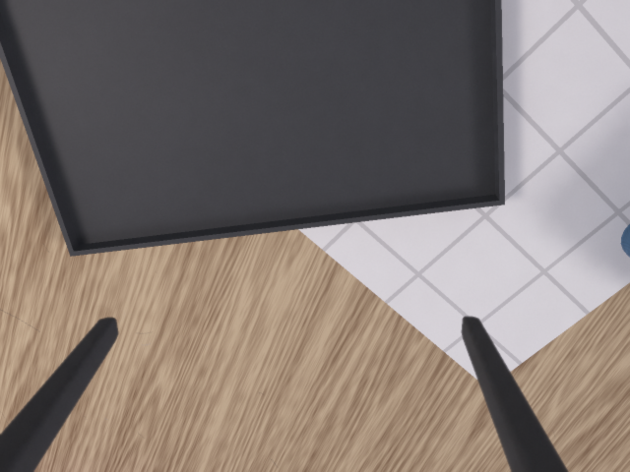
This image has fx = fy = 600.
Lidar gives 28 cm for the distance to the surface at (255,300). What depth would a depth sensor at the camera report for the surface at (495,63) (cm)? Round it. 22
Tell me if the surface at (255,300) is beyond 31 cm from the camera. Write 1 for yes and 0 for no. 0
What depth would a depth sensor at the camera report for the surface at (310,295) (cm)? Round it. 28
